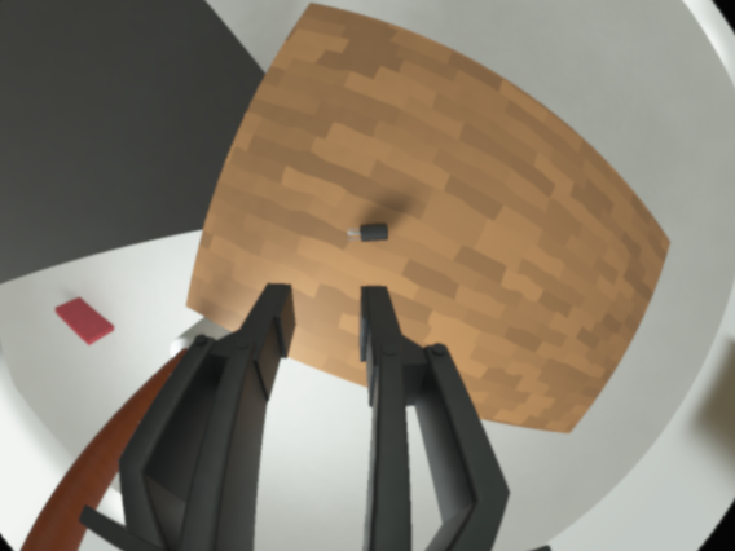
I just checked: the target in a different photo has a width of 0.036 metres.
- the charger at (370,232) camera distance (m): 0.347
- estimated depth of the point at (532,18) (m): 0.762
